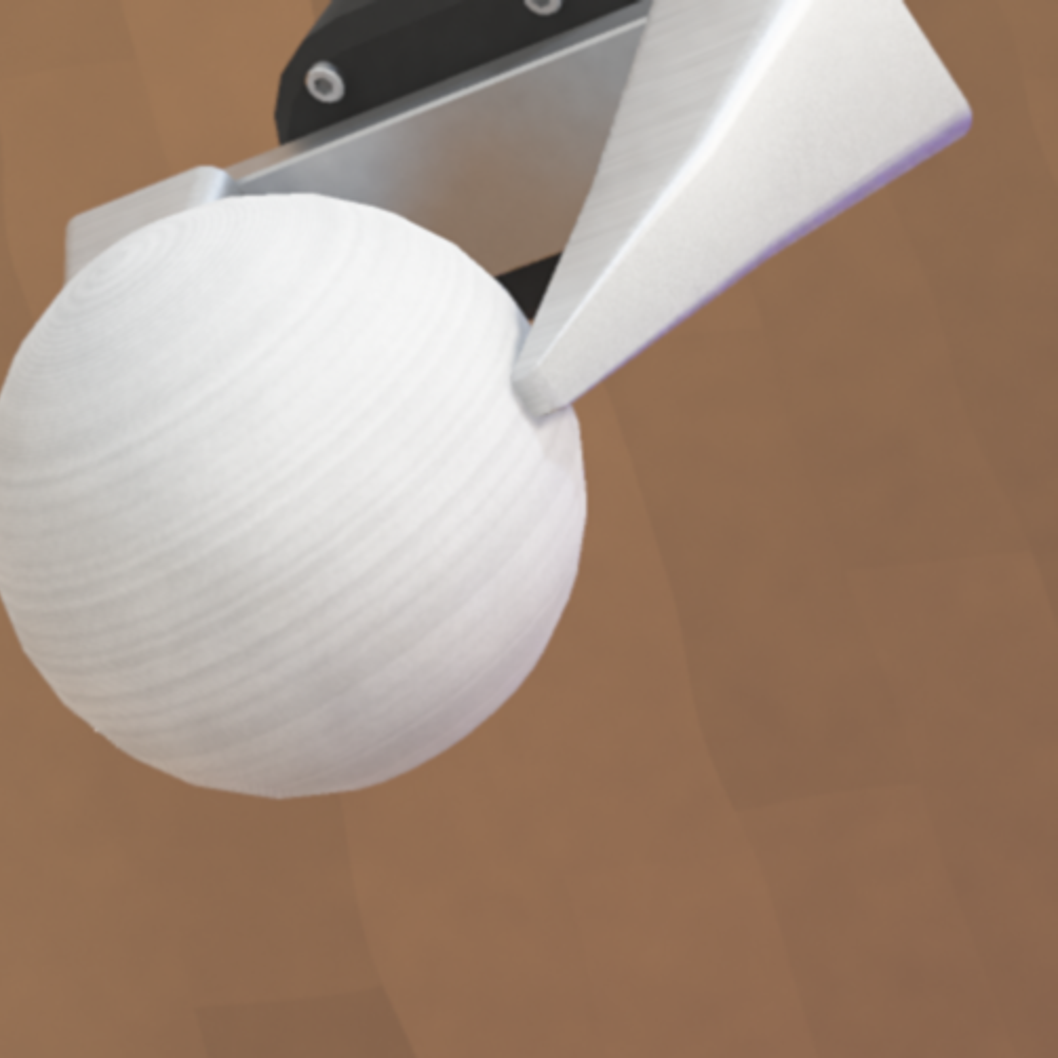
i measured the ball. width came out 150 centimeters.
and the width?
It looks closer to 6.1 centimeters, so I'd double-check that 150 centimeters.

